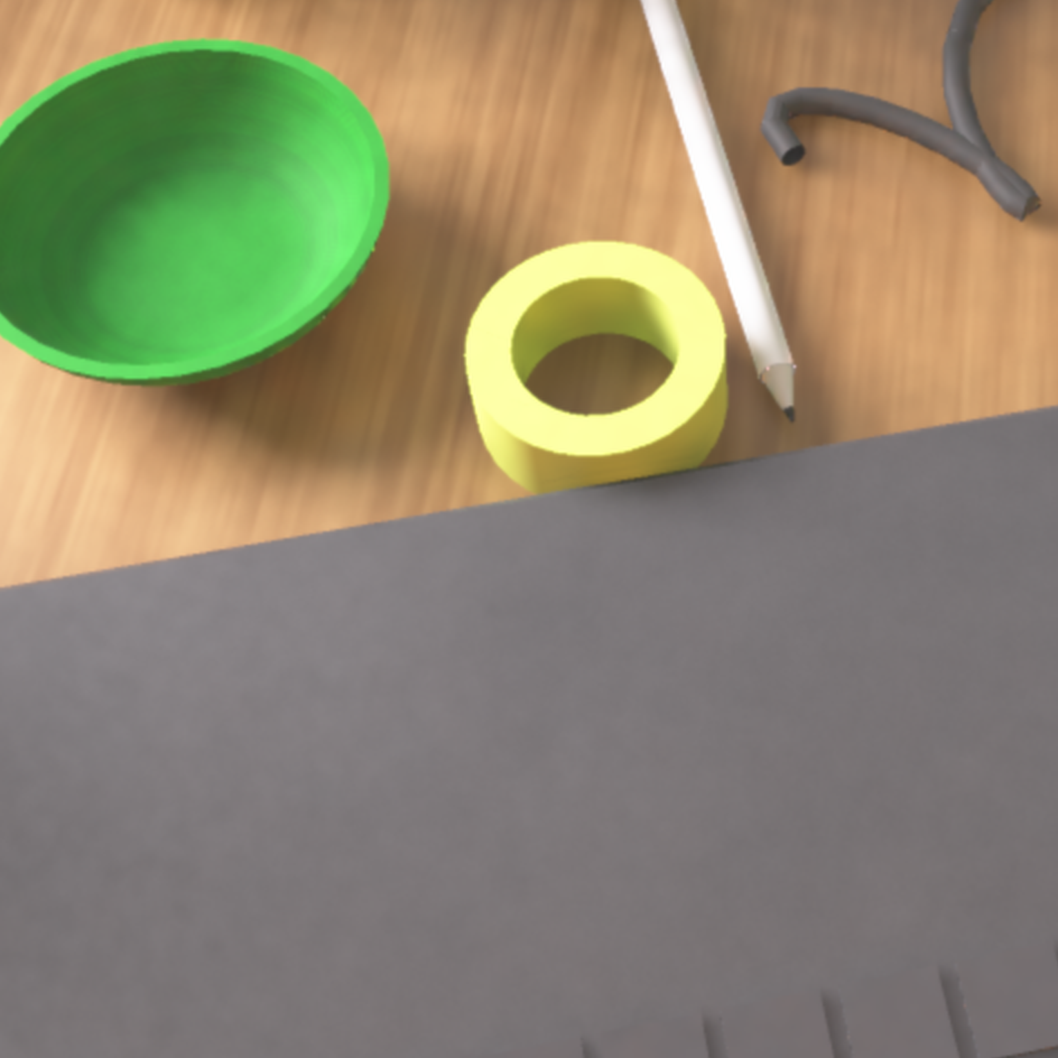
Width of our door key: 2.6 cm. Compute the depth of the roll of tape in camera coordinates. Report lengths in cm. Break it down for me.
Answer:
Physical size: about 4.7 cm
Endpoints: (472, 384), (721, 341)
Size in pixels = sqrt((721 - 472)^2 + (384 - 341)^2) = 253 px
Focal length: about 2110 px
Distance = focal length * physical size / size in pixels = 2110 * 4.7 / 253 = 39.2 cm
